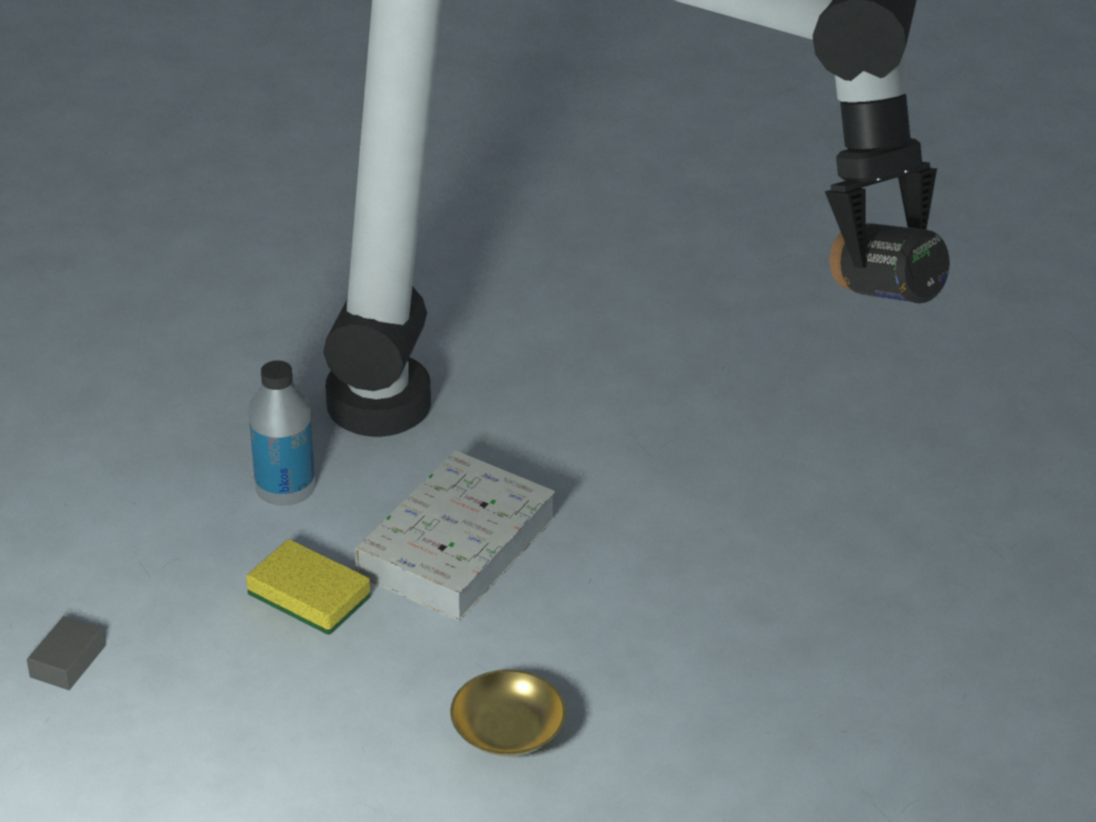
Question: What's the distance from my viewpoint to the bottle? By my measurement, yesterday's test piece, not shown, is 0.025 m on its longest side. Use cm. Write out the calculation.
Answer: Actual span ≈ 6.0 cm
Edge pixels: (250, 435), (312, 430)
Span in pixels = √((312 - 250)² + (435 - 430)²) = 62 px
Focal length ≈ 2220 px
Distance from the camera = focal length × actual span / span in pixels = 2220 × 6.0 / 62 = 214.8 cm
